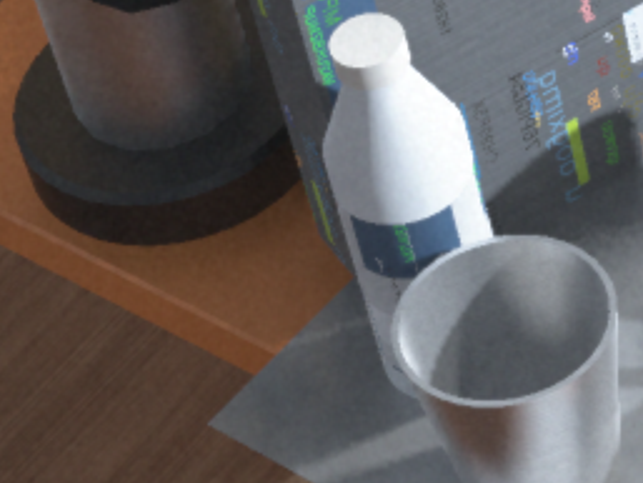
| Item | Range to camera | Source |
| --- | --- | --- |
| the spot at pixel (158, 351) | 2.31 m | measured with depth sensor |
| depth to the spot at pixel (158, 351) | 2.31 m |
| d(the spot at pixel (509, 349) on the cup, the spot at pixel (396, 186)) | 0.1 m |
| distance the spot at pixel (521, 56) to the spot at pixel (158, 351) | 0.71 m |
